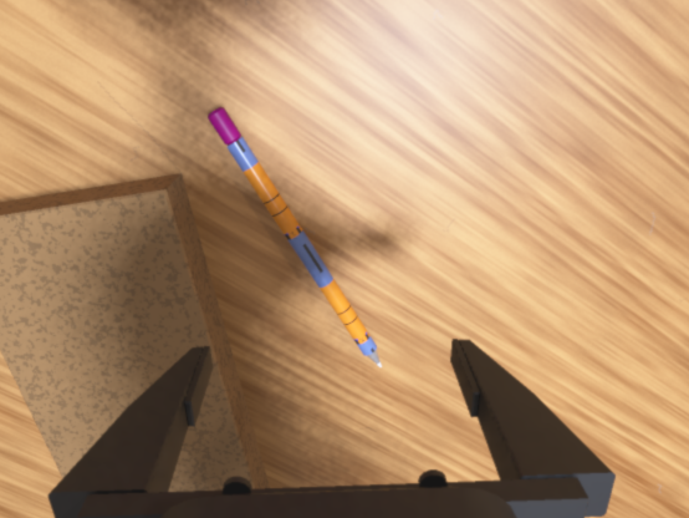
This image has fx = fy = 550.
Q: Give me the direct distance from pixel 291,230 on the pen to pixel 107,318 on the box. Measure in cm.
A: 8.3 cm.
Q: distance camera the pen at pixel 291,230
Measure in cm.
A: 22.9 cm.
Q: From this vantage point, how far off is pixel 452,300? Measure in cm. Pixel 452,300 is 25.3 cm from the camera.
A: 25.3 cm.
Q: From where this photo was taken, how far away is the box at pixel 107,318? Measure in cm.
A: 22.4 cm.
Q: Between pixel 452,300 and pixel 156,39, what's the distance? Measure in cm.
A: 16.3 cm.
